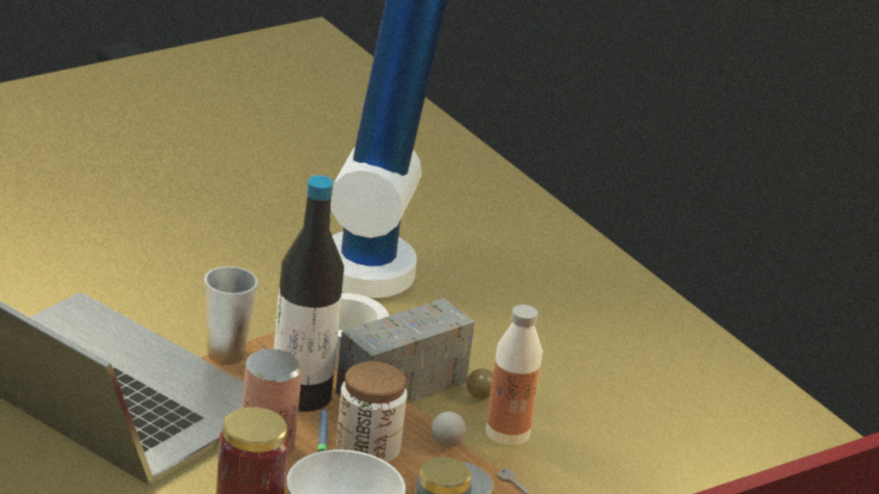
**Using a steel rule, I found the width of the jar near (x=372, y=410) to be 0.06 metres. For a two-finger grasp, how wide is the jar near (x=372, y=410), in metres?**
0.06

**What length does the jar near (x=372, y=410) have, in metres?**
0.08

